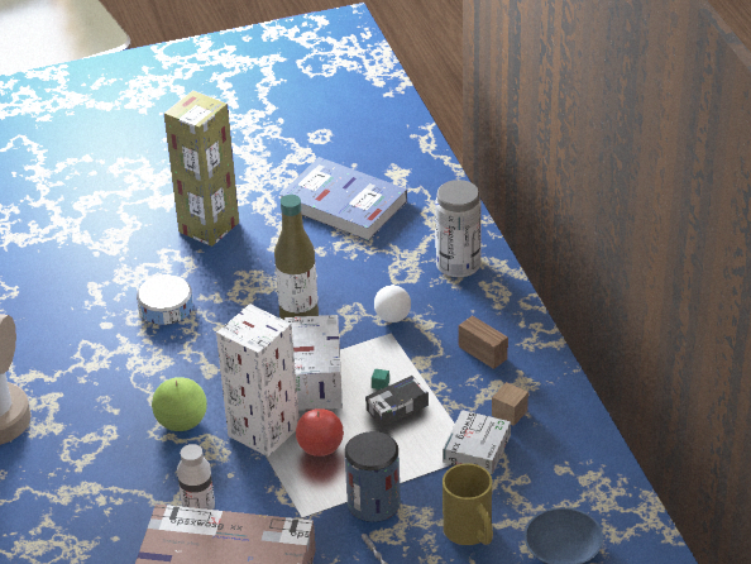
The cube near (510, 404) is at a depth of 2.84 m.
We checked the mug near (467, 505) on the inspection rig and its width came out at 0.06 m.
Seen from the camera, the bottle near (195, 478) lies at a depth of 2.51 m.
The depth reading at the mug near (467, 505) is 2.46 m.
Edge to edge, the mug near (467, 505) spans 0.06 m.
